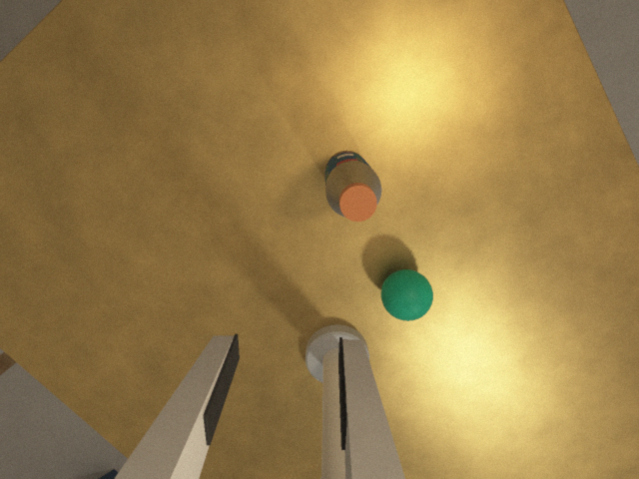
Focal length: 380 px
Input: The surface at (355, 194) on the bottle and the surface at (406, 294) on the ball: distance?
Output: 19.2 centimeters
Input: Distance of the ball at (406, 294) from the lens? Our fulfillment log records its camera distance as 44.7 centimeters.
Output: 44.7 centimeters
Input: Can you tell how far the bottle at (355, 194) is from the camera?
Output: 30.2 centimeters
